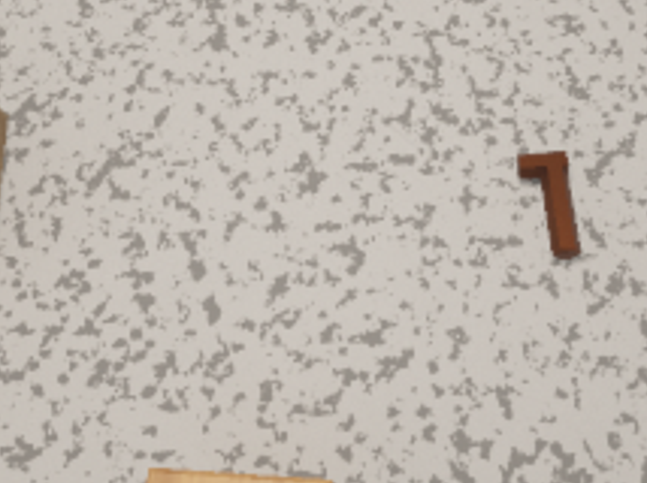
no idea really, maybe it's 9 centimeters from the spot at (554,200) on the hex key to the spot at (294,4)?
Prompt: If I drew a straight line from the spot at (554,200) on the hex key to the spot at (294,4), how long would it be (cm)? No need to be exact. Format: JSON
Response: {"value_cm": 13}

